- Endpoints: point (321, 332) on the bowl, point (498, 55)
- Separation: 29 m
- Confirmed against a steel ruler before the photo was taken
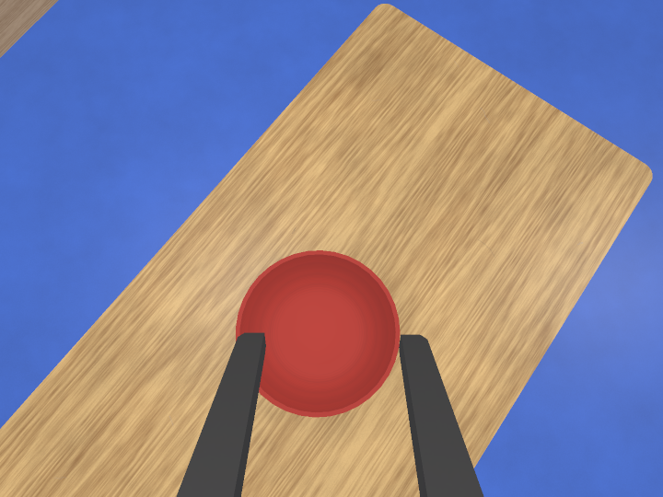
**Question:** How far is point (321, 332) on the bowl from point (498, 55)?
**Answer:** 29 m can't be right. It looks like about 28.6 cm.

